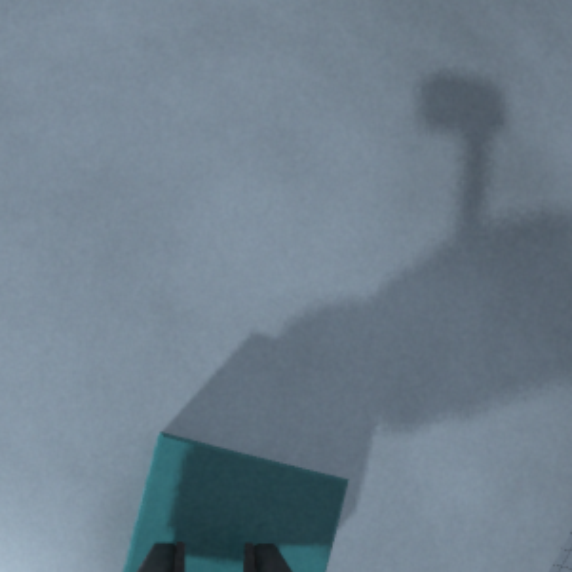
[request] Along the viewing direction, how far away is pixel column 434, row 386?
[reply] 24.2 centimeters
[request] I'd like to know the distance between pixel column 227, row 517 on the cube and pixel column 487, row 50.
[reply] 33.5 centimeters
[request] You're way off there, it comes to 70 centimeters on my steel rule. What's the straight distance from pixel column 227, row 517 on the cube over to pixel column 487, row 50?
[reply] 70 centimeters
